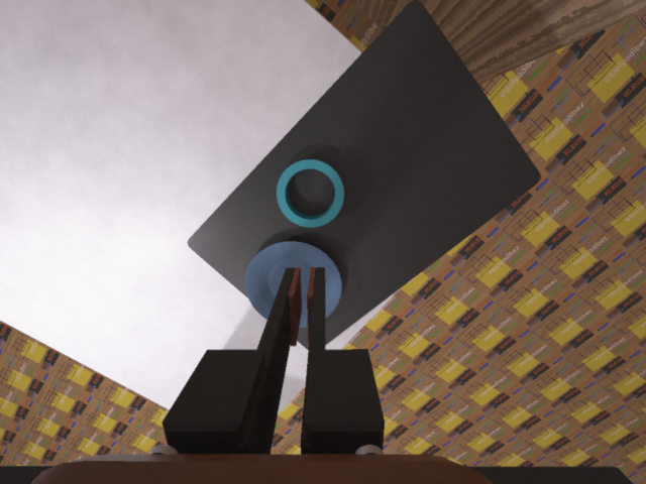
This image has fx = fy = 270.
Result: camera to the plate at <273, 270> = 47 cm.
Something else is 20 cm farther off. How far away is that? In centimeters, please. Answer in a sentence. That would be 67 cm.
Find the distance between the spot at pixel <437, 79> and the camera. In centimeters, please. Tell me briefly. 37.4 cm.
